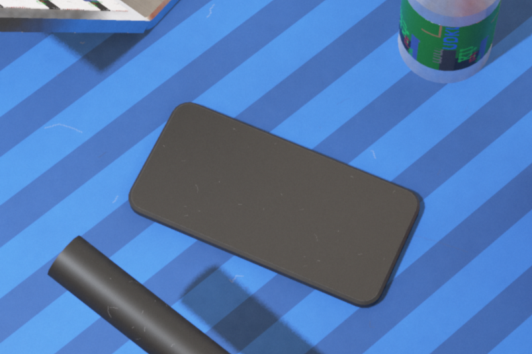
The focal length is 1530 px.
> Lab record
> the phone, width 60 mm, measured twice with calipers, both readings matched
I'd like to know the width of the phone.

60 mm

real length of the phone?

approximately 124 mm

